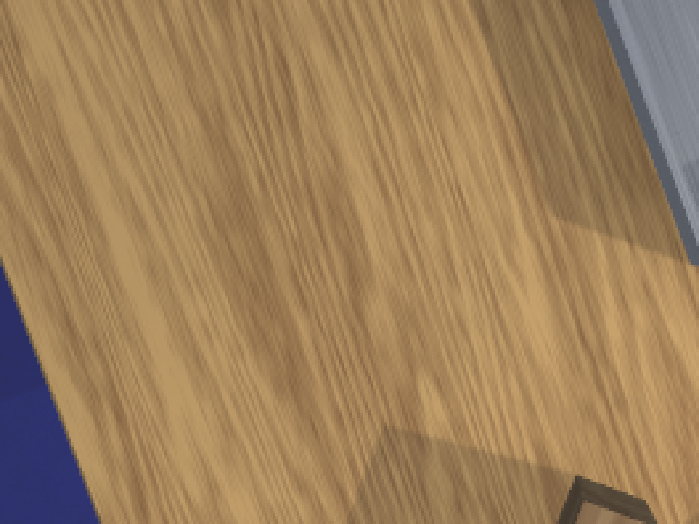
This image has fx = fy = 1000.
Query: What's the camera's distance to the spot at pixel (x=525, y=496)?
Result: 35.5 centimeters
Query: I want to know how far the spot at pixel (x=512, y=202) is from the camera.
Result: 35.2 centimeters
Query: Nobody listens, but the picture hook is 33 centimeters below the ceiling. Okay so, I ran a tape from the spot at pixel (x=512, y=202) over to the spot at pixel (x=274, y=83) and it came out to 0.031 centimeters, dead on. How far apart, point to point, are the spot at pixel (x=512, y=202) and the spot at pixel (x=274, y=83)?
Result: About 9.3 centimeters, going by the photo. Is 0.031 centimeters a typo?
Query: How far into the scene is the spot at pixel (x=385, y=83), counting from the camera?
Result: 35.7 centimeters
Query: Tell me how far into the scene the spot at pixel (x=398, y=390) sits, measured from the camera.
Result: 36.1 centimeters
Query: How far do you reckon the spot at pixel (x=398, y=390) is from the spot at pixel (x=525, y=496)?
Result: 6 centimeters
